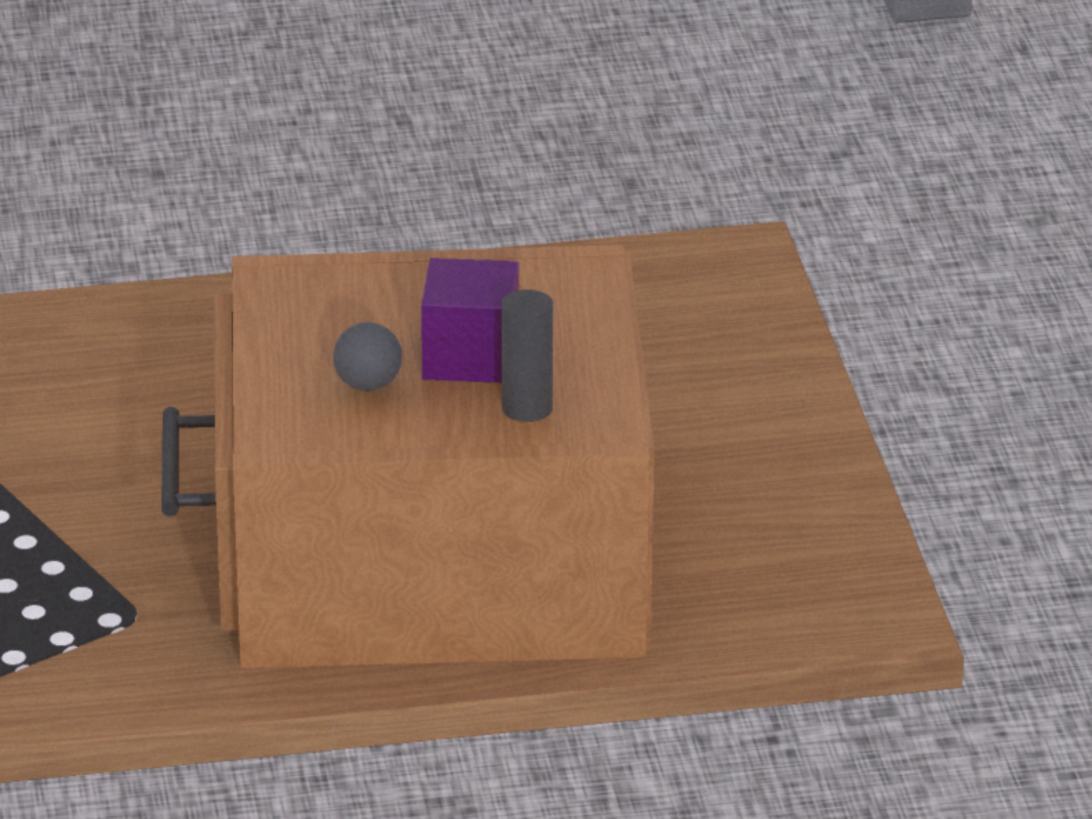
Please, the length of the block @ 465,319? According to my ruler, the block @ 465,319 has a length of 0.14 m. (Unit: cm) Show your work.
Real size = 14.0 cm (your figure)
No estimate is needed, so the answer is 14.0 cm.
